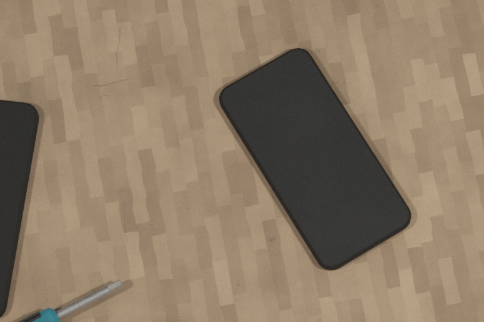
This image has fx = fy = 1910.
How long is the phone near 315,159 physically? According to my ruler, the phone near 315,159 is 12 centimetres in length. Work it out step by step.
Actual size ~ 12.0 cm (your figure)
So the length is 12.0 cm.
